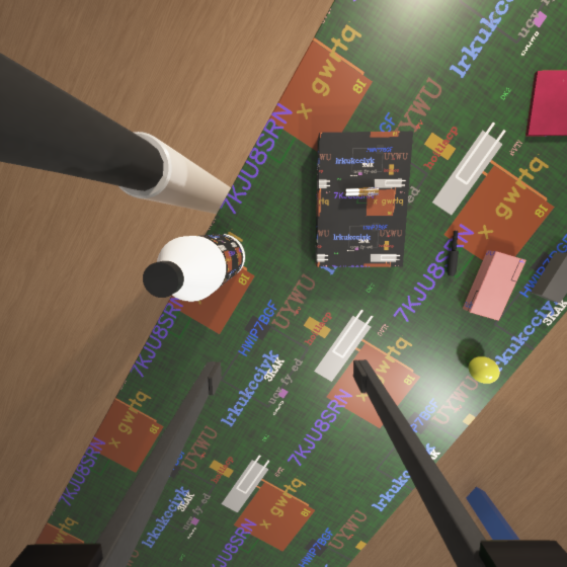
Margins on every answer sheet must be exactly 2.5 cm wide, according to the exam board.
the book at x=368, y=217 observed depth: 39.9 cm
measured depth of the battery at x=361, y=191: 38.3 cm
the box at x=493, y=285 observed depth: 41.6 cm
